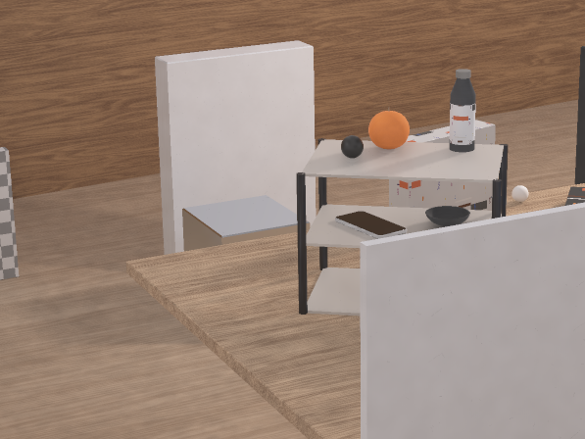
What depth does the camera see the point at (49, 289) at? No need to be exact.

17 feet

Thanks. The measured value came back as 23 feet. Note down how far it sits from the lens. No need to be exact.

23 feet

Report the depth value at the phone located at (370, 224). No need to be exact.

13 feet

